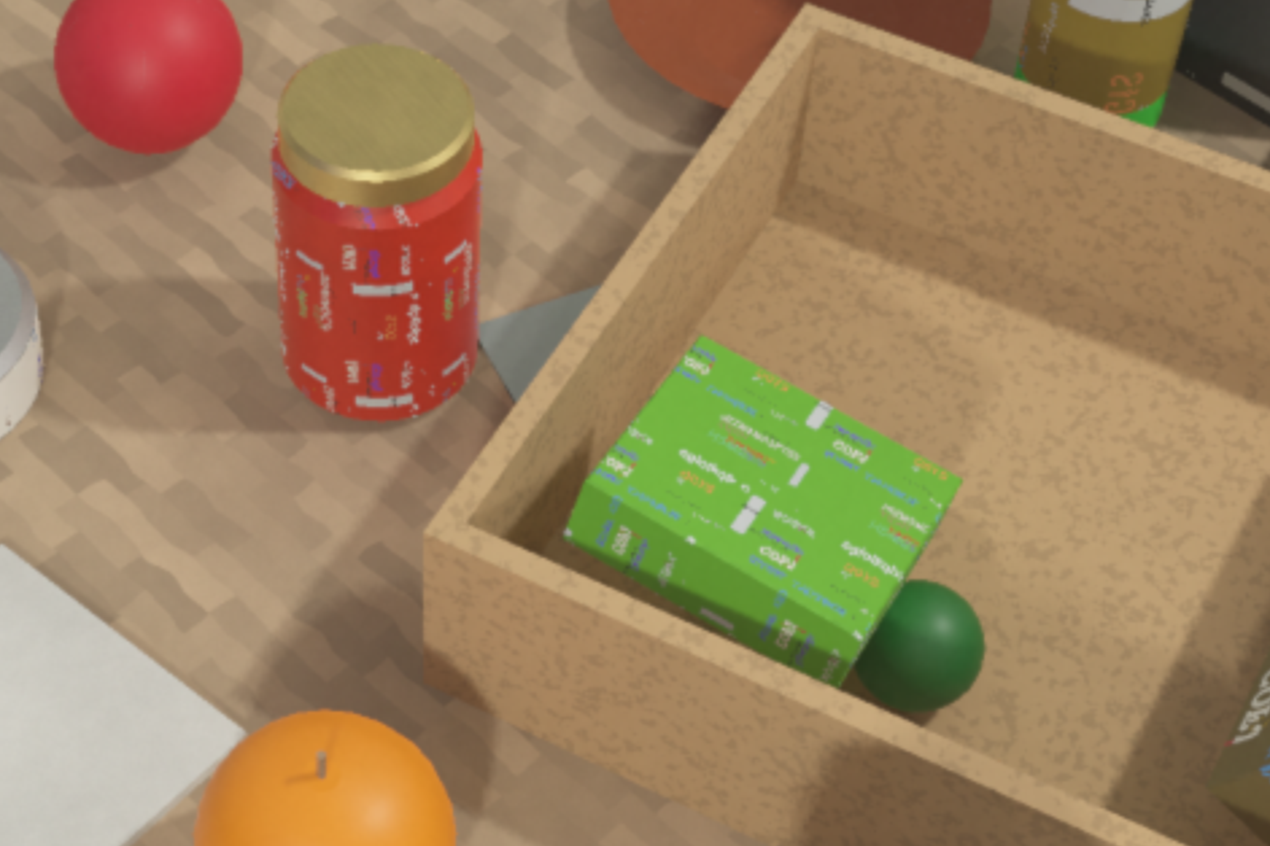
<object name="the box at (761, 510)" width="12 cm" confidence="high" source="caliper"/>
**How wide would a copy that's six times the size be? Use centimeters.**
72 cm

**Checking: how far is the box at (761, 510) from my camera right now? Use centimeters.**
approx. 108.8 cm

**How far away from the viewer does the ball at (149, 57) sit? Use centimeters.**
approx. 129.5 cm

